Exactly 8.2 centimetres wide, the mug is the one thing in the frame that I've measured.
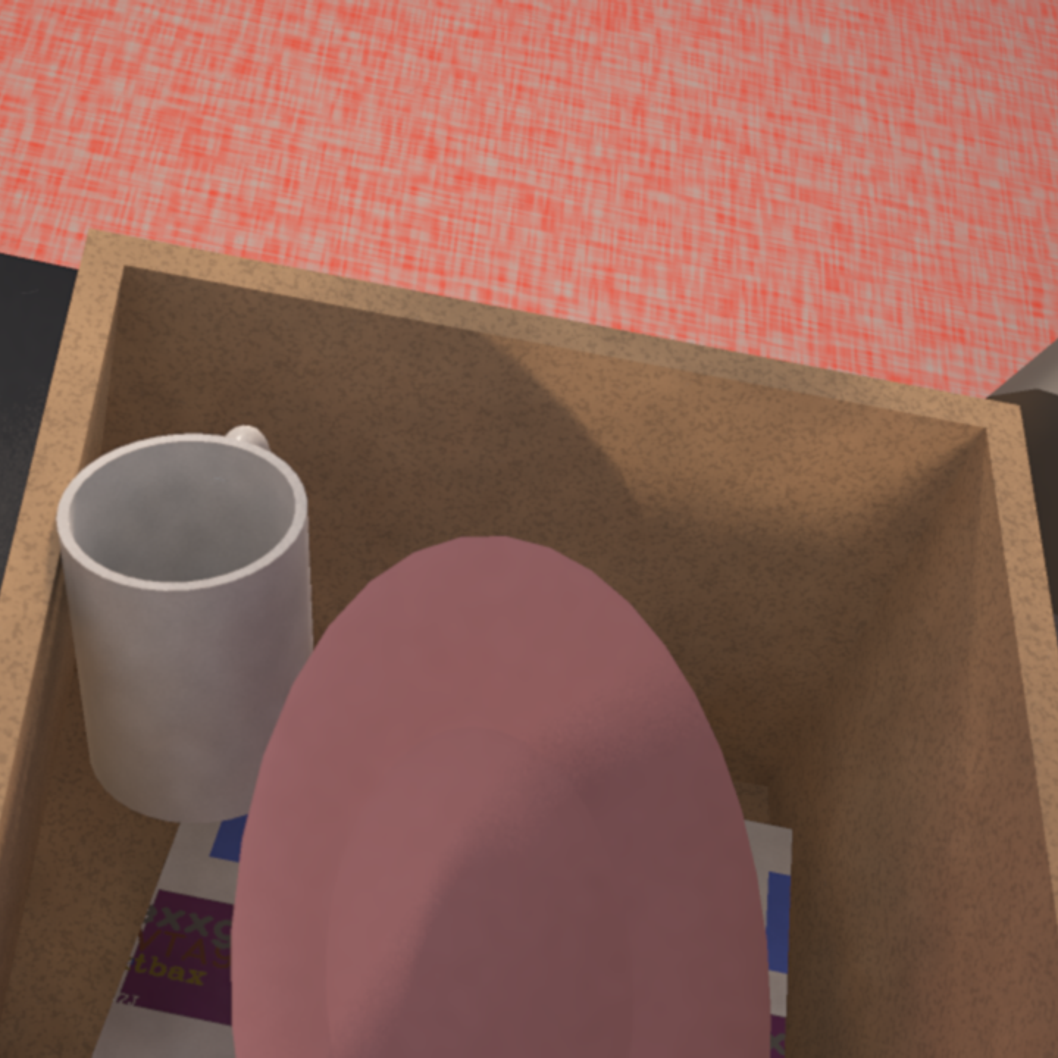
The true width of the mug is 8.2 centimetres.
